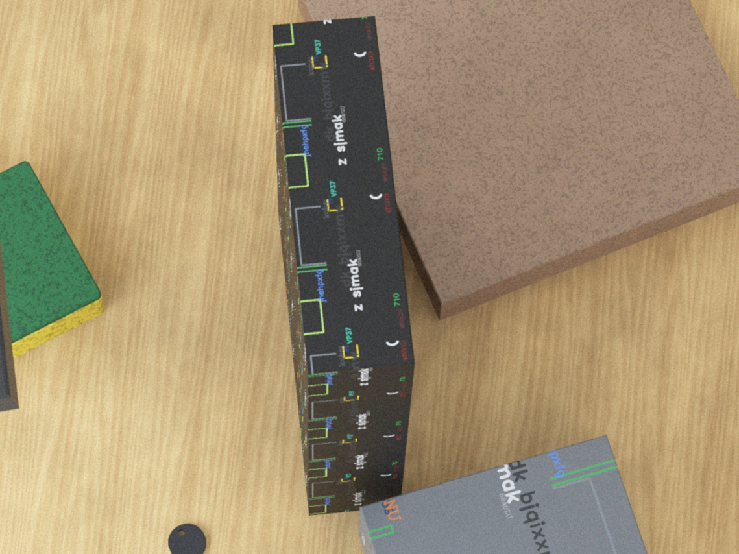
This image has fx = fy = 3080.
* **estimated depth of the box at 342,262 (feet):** 5.3
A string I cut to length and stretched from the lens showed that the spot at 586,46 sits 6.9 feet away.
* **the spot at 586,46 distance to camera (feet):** 6.9
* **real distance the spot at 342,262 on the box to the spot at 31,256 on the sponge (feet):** 1.2
